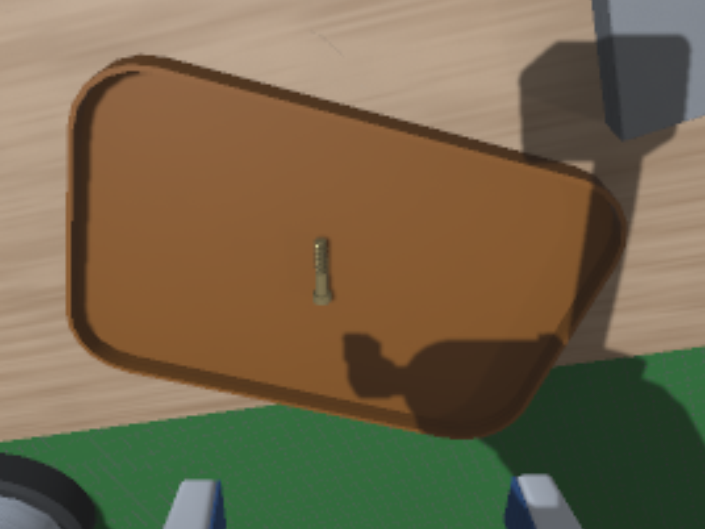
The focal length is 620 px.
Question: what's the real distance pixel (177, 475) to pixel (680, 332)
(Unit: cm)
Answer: 25.9

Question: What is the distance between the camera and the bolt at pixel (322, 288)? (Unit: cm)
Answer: 25.2

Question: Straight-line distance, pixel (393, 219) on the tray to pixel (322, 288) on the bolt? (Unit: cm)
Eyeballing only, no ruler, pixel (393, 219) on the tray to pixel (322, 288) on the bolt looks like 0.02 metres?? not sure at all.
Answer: 4

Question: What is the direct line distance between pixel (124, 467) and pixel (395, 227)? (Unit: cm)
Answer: 20.4

